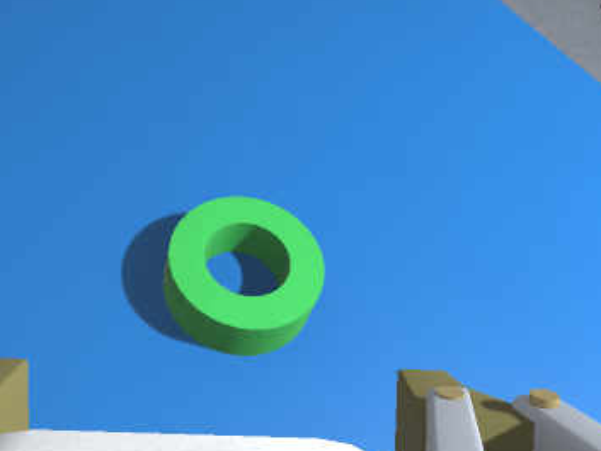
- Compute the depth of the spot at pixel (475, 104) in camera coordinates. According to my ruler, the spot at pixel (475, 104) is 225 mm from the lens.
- 225 mm.
